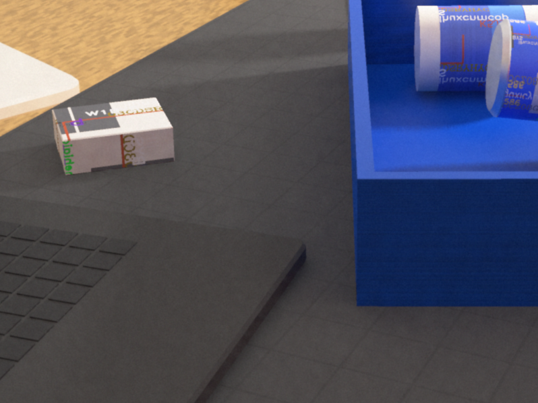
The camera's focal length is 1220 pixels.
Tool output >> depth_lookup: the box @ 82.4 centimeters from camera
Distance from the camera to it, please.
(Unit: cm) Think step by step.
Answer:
Distance from the camera = 82.4 cm (from the question)
No estimate is needed, so the answer is 82.4 cm.
